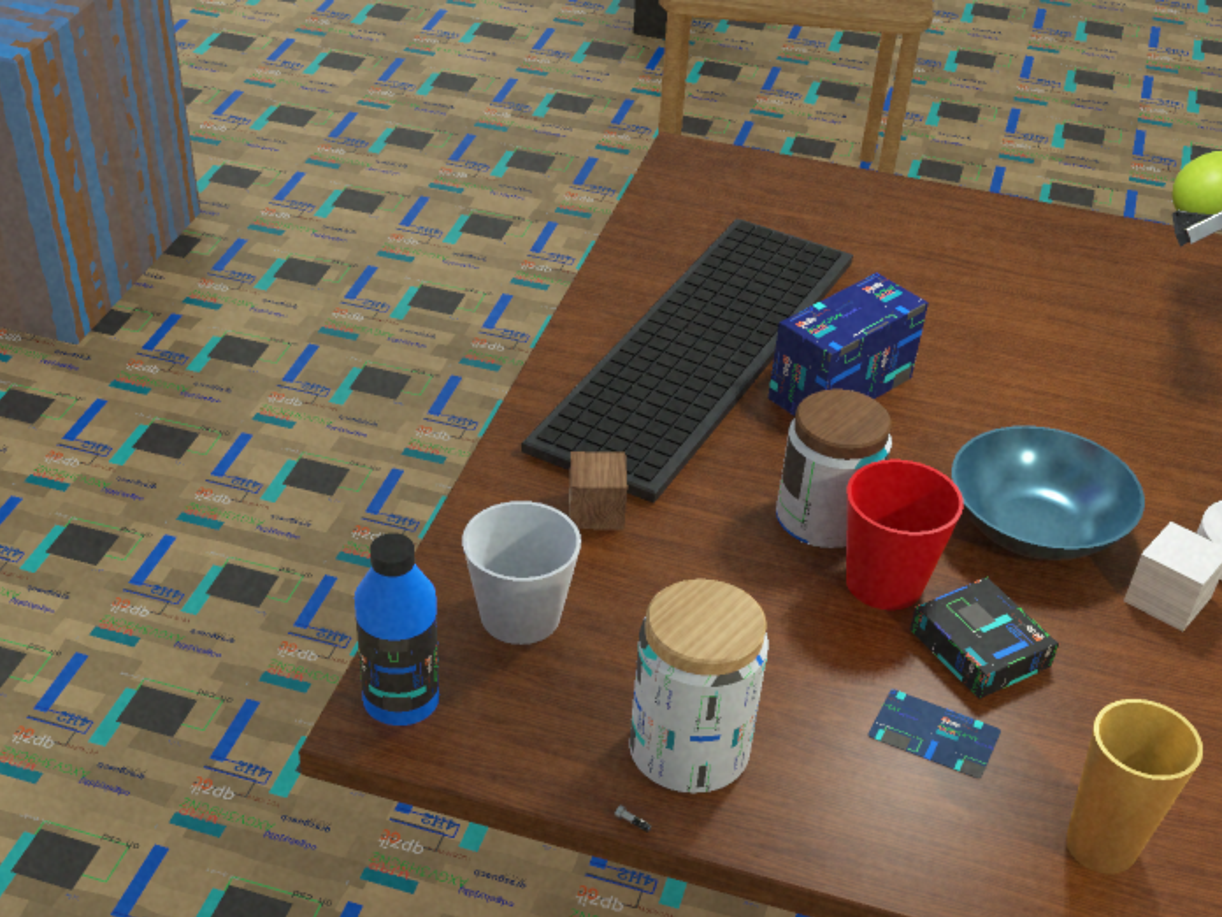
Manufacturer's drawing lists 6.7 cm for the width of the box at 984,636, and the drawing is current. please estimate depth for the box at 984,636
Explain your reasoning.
True size ≈ 6.7 cm, as given
Opposite edges: (943, 596), (1024, 677)
Size in the image = √((1024 - 943)² + (677 - 596)²) = 115 px
Focal length ≈ 1610 px
Depth = focal length · true size / size in the image = 1610 · 6.7 / 115 = 93.8 cm
